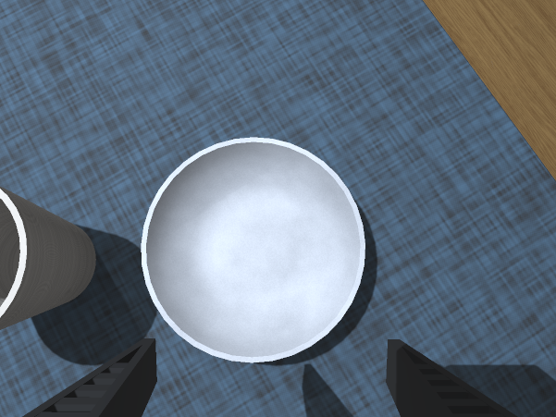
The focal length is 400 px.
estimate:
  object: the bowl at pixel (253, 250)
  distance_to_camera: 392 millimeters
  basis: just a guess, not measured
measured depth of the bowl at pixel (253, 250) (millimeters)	267
